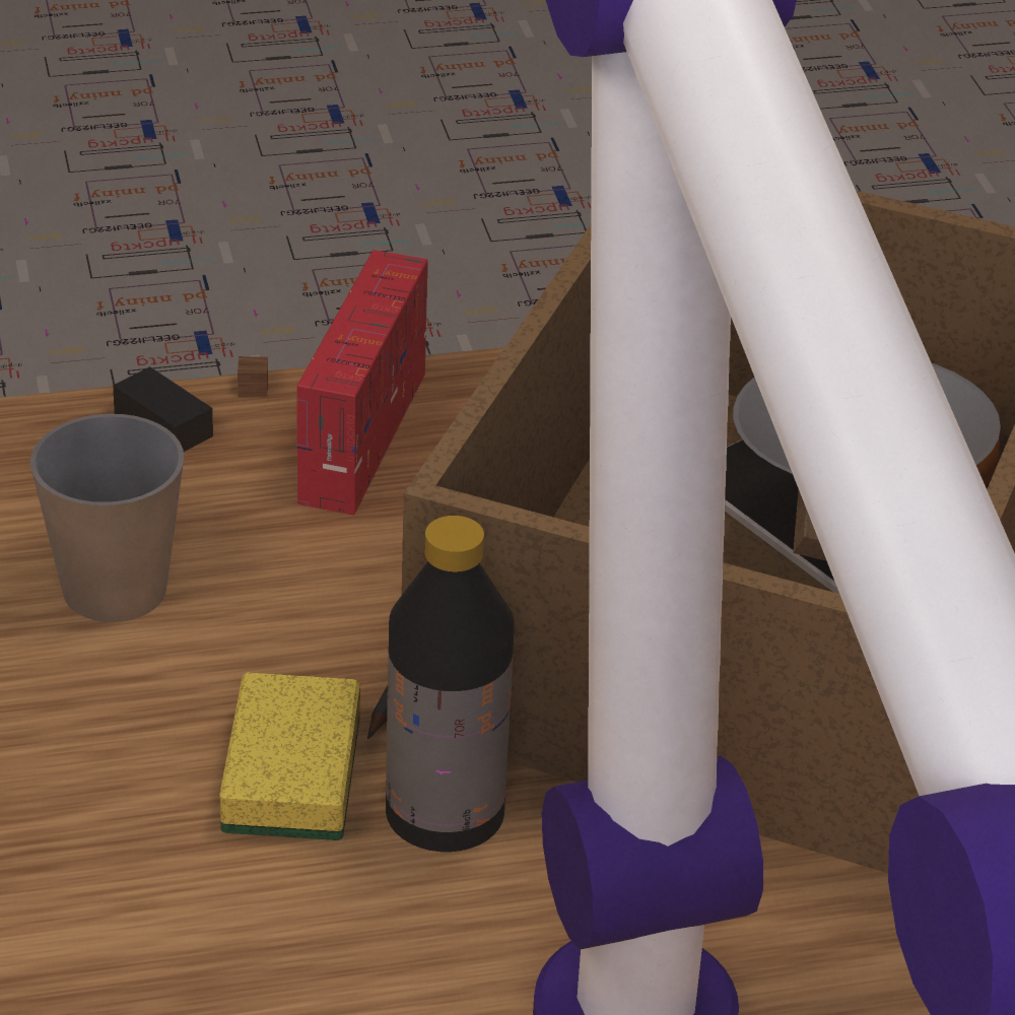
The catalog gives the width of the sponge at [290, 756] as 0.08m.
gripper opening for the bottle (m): 0.07
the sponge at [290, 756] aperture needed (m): 0.08
